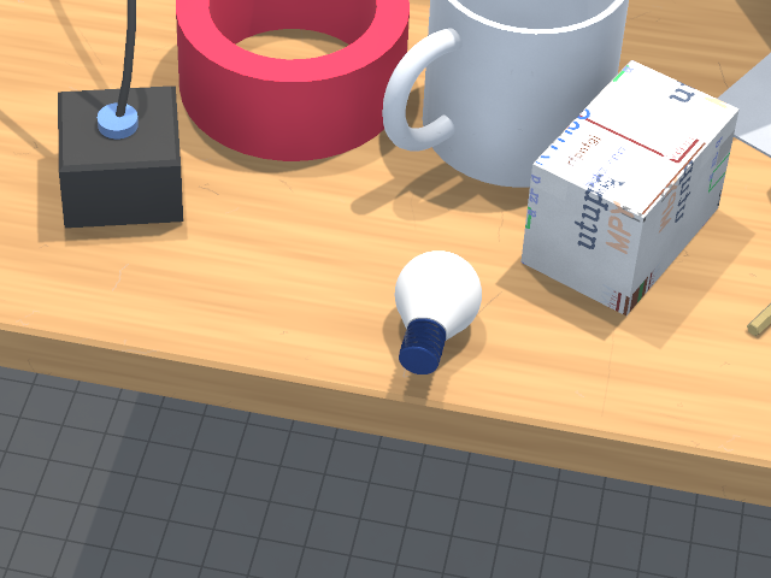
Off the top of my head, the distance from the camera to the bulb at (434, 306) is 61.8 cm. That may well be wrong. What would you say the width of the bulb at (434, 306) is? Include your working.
Depth ≈ 90.3 cm
Edge pixels: (399, 312), (477, 312)
Size in pixels = 477 - 399 = 78 px
Focal length ≈ 2200 px
Physical size = depth * size in pixels / focal length = 90.3 * 78 / 2200 = 3.2 cm
